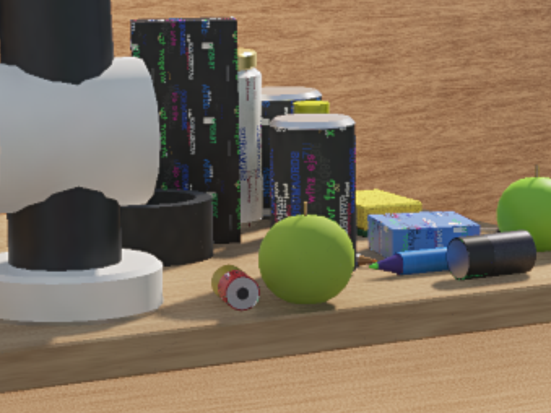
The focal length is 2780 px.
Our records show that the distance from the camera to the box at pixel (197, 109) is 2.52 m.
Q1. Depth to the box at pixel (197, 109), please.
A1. 2.52 m

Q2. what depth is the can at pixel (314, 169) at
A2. 2.32 m

